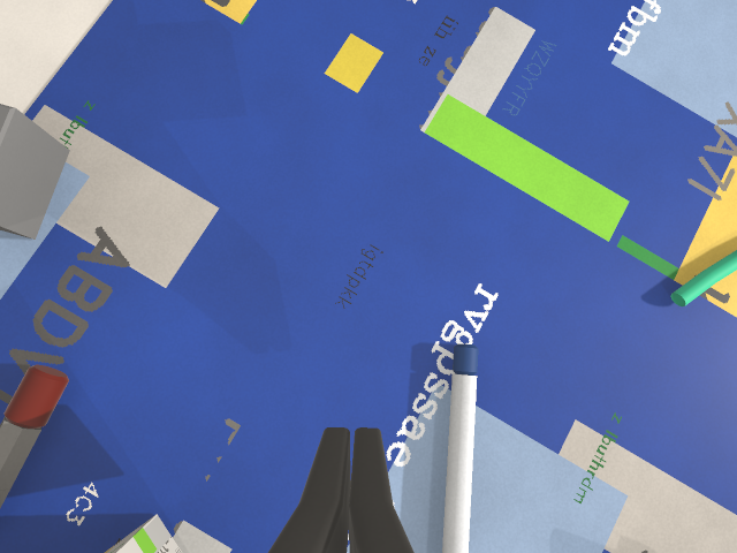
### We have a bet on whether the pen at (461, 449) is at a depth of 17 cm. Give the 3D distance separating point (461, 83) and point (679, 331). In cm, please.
10.6 cm.

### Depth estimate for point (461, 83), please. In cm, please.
16.8 cm.

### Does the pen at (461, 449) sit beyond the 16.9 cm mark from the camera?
No.

